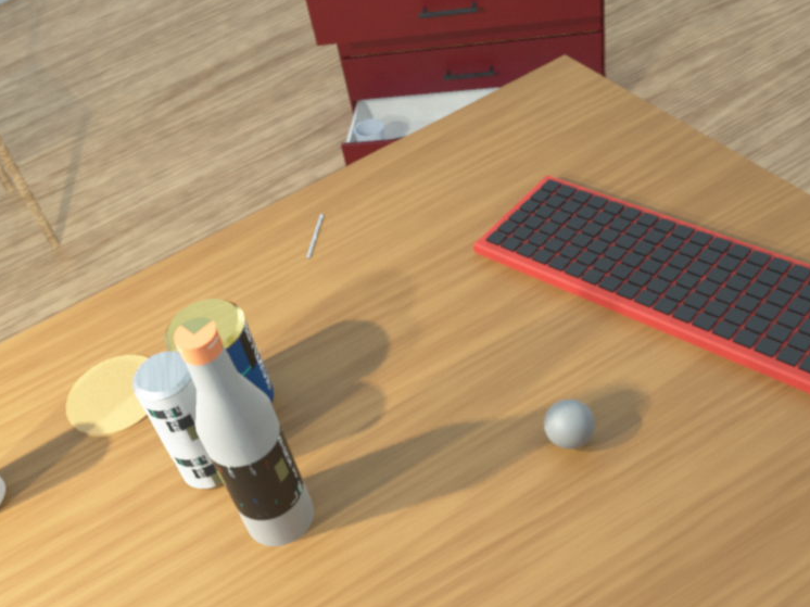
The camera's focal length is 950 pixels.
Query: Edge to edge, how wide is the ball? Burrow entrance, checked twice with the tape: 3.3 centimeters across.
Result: 4 centimeters
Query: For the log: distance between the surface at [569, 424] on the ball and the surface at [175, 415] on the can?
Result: 32.2 centimeters
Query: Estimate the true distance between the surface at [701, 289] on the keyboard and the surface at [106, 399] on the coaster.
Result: 58.1 centimeters
